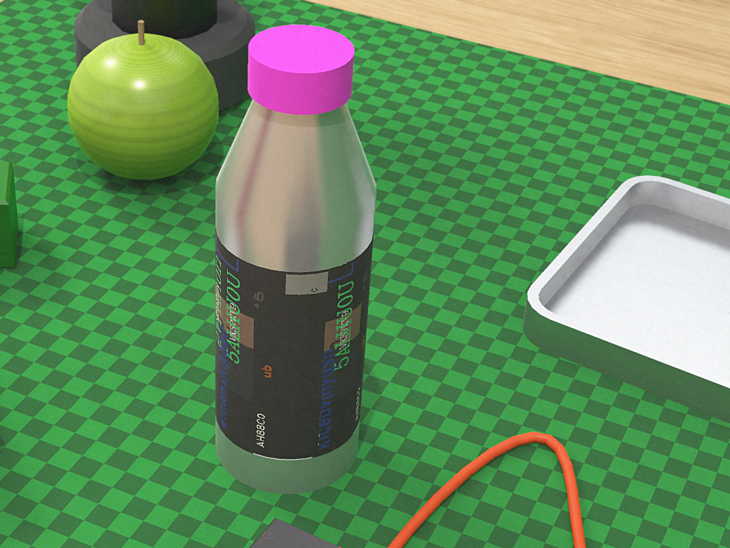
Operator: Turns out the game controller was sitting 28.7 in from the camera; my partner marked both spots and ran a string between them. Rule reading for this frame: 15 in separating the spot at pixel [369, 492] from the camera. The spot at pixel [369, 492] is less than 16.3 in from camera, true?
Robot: Yes
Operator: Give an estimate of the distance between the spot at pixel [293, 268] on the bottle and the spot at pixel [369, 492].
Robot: 2.9 in
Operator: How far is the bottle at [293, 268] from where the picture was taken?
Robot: 13.3 in
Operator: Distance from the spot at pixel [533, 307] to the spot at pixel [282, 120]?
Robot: 5.2 in
